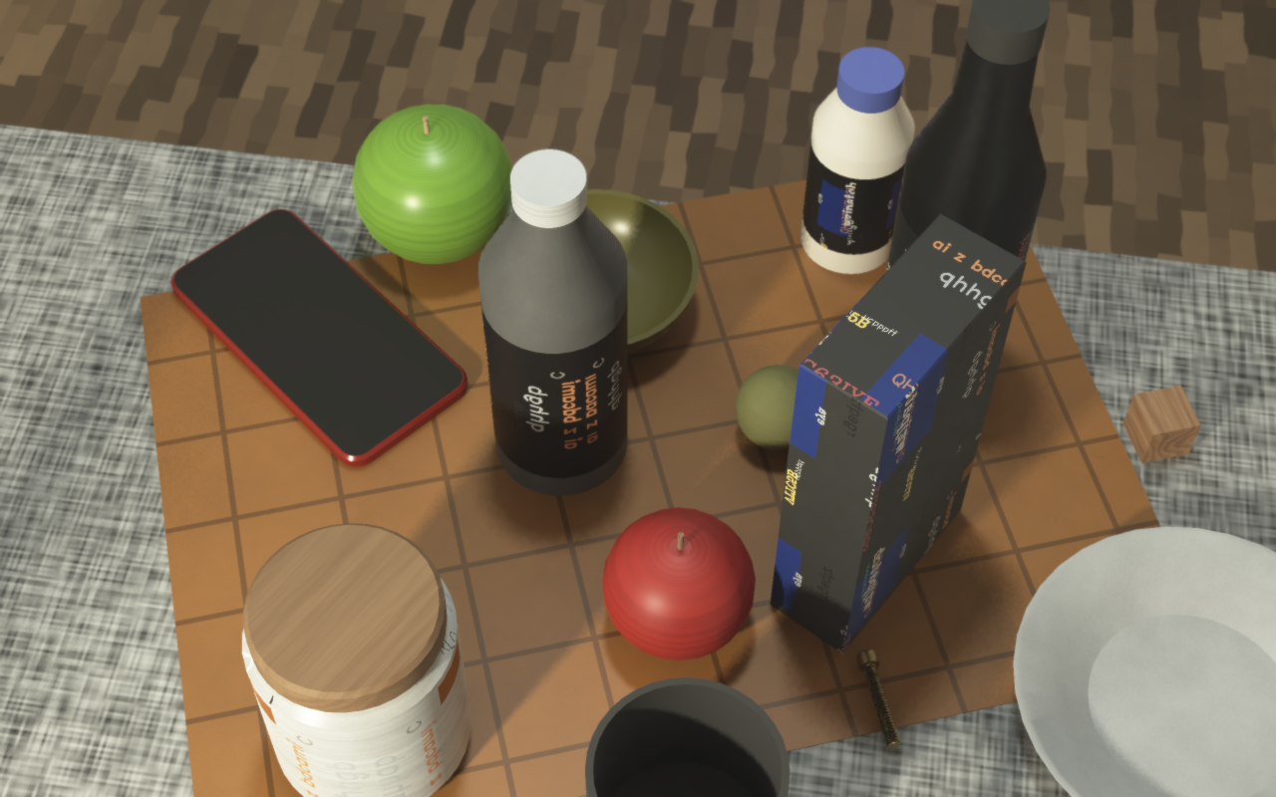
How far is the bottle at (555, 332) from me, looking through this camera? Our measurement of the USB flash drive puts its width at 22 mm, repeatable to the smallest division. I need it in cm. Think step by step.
Real size ~ 6.0 cm
Endpoints: (484, 324), (627, 320)
Size in the image = sqrt((627 - 484)**2 + (324 - 320)**2) = 143 px
Focal length ~ 1910 px
Distance from the camera = focal length * real size / size in the image = 1910 * 6.0 / 143 = 80.1 cm
